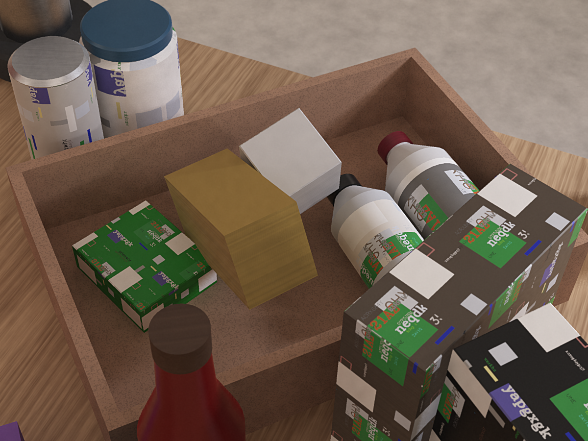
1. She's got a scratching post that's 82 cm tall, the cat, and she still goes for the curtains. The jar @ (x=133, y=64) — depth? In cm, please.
78.7cm
